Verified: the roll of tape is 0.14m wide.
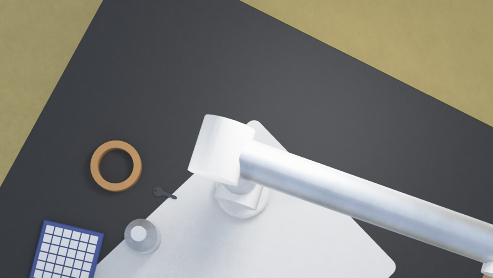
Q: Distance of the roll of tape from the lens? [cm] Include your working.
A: Actual size ≈ 14.0 cm (given)
Endpoints: (98, 147), (134, 184)
Apparent size = √((134 - 98)² + (184 - 147)²) = 52 px
Focal length ≈ 1130 px
Distance from the camera = focal length × actual size / apparent size = 1130 × 14.0 / 52 = 304.2 cm
